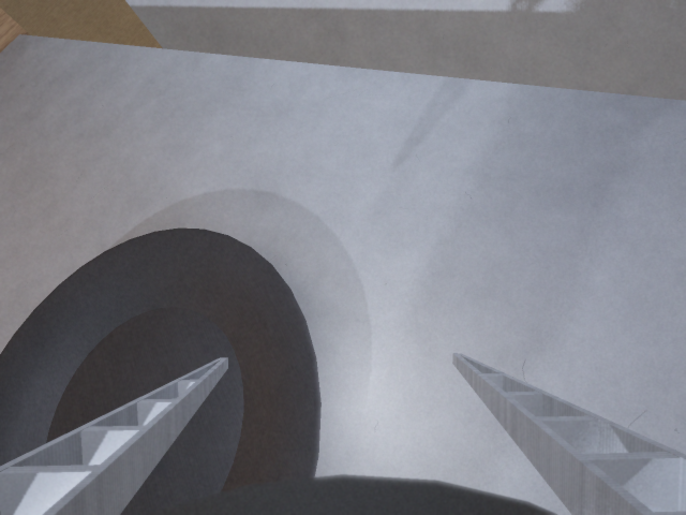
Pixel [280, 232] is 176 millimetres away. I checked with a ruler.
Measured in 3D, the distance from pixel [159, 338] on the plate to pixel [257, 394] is 64 millimetres.
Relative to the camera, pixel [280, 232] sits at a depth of 176 millimetres.
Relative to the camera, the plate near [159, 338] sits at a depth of 166 millimetres.
